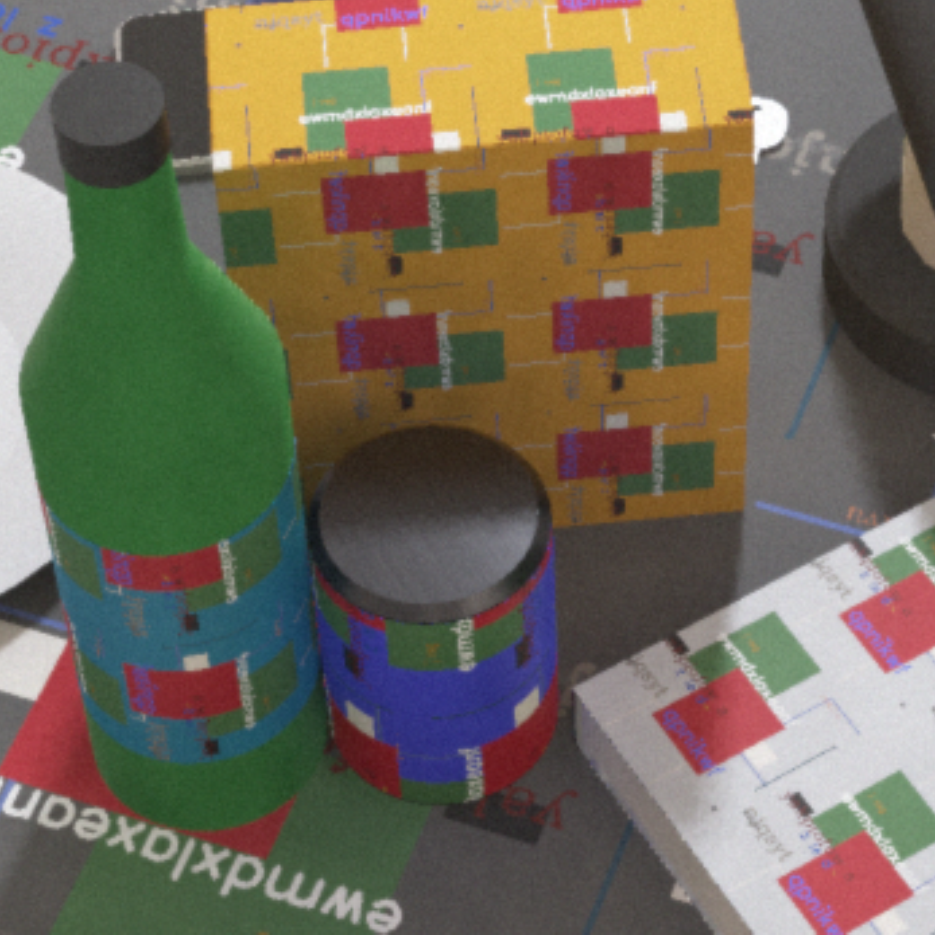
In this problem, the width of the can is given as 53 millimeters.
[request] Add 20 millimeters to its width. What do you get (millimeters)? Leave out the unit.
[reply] 73
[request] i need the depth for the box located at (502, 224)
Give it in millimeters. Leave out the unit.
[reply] 857
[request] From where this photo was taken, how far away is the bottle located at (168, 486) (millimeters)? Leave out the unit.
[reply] 792
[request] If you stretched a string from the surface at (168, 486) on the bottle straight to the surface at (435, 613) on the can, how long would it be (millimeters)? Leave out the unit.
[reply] 76
